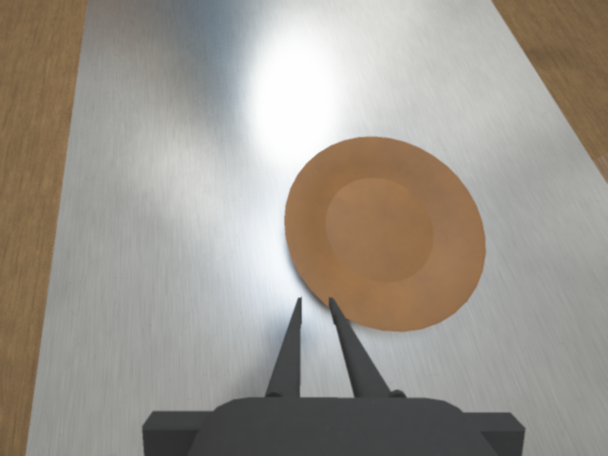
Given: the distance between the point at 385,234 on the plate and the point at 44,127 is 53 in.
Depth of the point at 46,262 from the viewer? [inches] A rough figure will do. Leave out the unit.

31

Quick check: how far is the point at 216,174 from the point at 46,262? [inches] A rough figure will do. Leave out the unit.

36

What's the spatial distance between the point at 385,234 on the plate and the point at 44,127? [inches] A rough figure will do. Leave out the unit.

53

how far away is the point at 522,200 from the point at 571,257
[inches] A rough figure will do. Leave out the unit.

3

